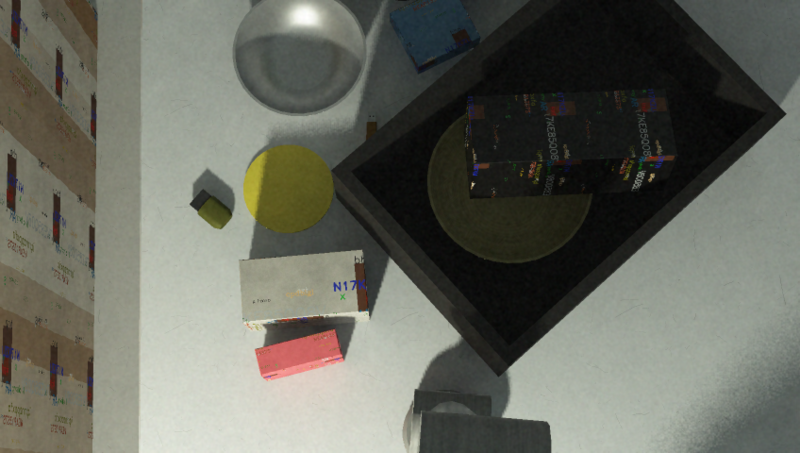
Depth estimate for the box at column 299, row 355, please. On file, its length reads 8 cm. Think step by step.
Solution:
Real size = 8.0 cm (from the question)
Opposite edges: (259, 365), (339, 344)
Size in pixels = √((339 - 259)² + (365 - 344)²) = 83 px
Focal length ≈ 1260 px
Distance = focal length × real size / size in pixels = 1260 × 8.0 / 83 = 121.4 cm
